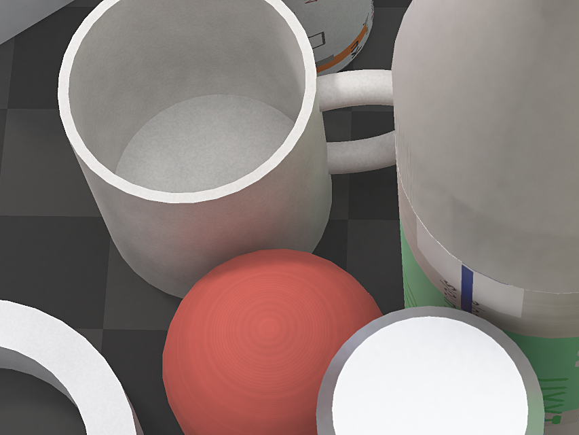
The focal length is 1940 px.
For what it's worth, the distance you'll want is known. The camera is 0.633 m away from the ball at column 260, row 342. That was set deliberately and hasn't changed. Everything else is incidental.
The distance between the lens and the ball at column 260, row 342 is 0.633 m.
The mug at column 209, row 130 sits 0.746 m from the camera.
